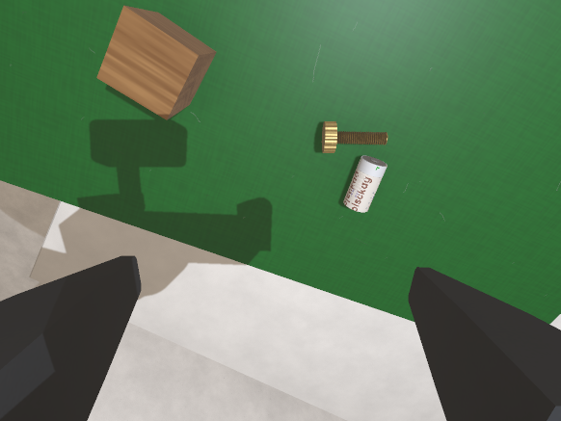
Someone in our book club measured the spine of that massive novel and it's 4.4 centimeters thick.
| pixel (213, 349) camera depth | 46 centimeters |
